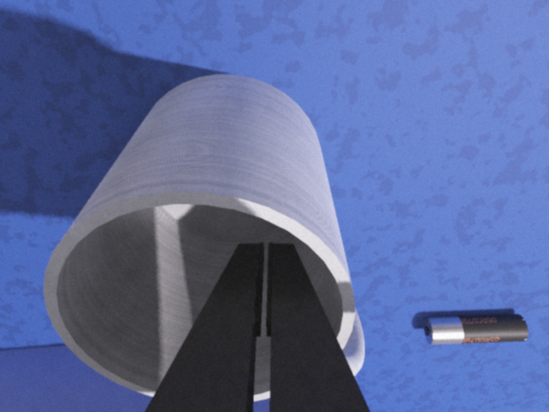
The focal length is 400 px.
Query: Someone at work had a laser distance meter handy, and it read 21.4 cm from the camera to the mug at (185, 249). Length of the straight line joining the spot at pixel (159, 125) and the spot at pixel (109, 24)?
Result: Around 6.5 cm
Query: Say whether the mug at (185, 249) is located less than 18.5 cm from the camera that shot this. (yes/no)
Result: No
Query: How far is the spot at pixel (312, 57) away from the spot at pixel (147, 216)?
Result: Around 11.1 cm
